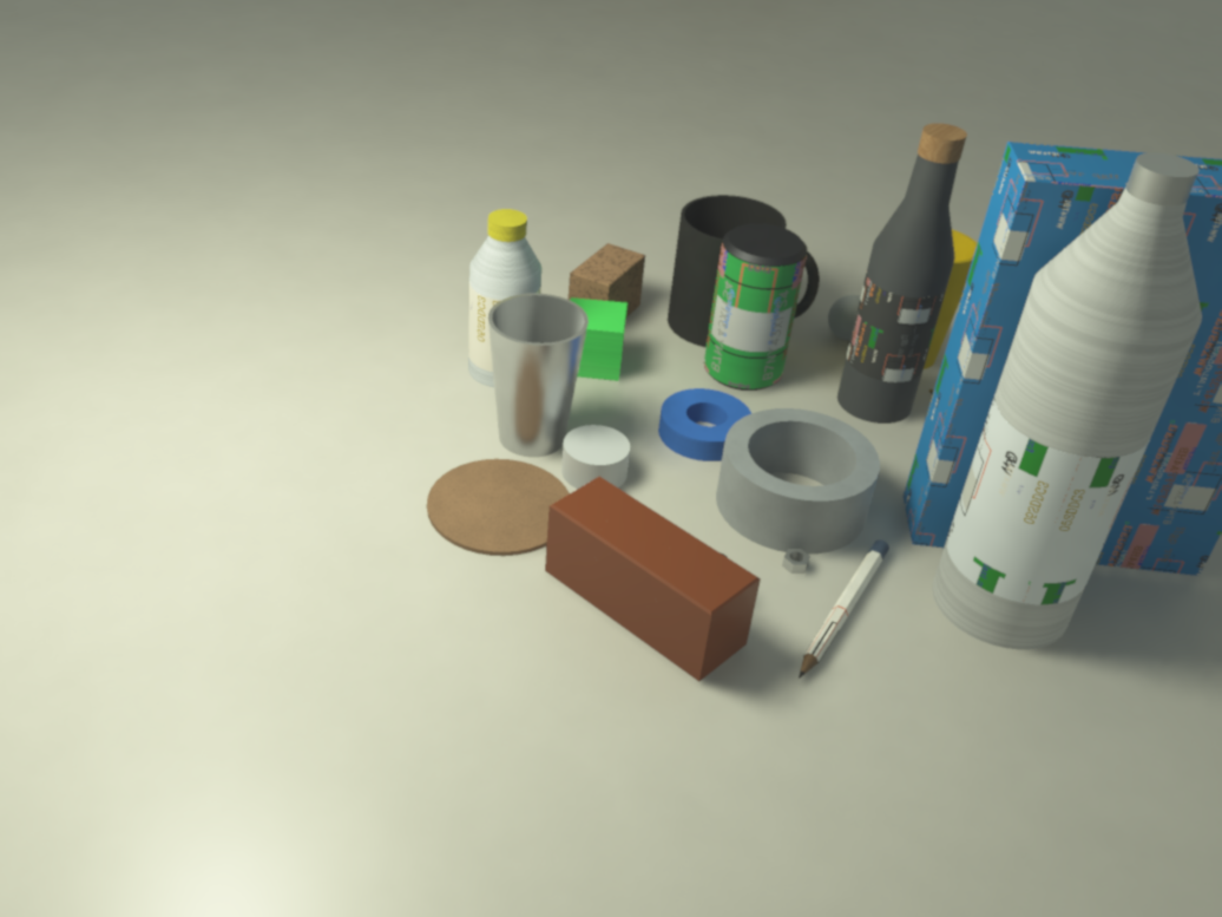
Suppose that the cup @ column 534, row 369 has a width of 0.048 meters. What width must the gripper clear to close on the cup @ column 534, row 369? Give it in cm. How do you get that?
Real size ≈ 4.8 cm (as stated)
Answer: 4.8 cm
